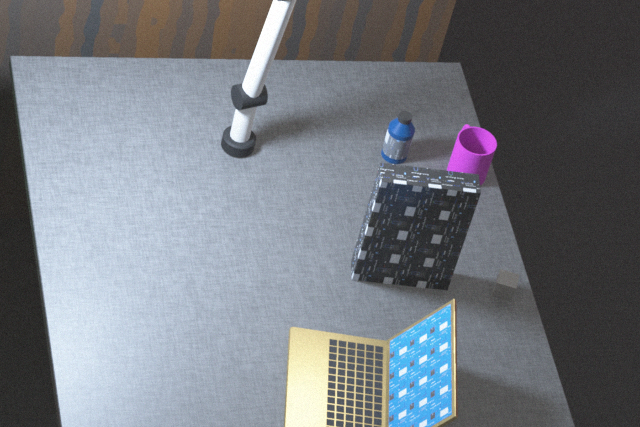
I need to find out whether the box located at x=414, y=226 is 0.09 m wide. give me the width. around 0.22 m
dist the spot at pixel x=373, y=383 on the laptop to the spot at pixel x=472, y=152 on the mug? around 0.73 m
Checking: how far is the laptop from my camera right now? around 4.8 m
